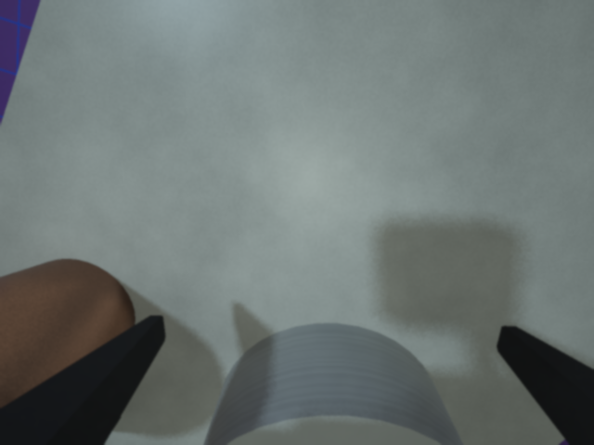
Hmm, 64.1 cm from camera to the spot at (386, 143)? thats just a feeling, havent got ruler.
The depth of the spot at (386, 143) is 11.7 cm.
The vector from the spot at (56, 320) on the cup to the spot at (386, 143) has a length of 13.3 cm.
